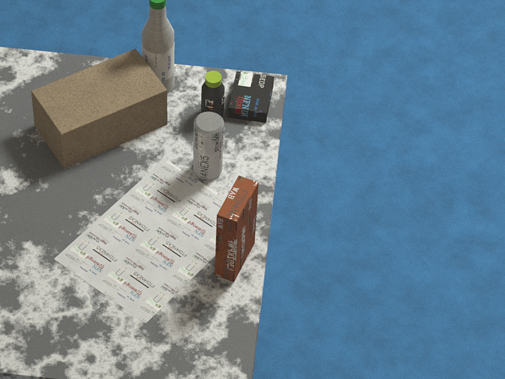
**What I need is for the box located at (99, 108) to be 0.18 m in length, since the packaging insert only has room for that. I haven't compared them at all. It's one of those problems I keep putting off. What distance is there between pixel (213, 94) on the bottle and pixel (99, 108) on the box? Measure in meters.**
0.21

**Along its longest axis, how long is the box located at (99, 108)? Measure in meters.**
0.24

